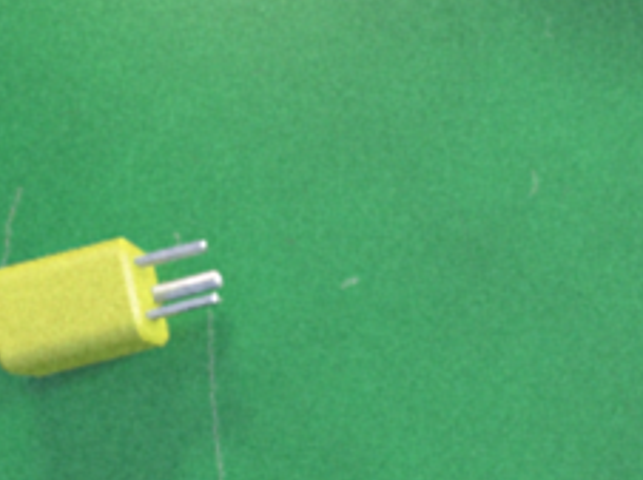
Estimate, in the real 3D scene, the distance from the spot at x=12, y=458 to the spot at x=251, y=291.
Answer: Roughly 7.3 cm in a straight line.
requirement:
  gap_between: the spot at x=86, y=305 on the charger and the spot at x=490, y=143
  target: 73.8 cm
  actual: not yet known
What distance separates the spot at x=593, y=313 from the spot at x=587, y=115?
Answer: My estimate is 5 cm.
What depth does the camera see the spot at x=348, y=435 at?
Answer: Depth: 21.6 cm.
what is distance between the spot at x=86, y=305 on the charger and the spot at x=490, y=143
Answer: About 10.7 cm apart.
